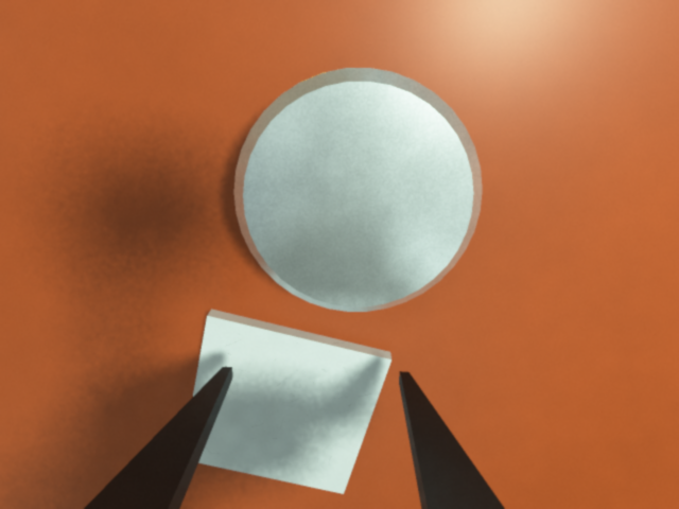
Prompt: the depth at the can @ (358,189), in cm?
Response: 14.4 cm

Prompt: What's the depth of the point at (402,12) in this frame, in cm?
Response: 15.7 cm

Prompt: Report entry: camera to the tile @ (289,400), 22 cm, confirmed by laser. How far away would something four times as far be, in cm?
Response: 88 cm

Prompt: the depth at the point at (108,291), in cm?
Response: 20.8 cm

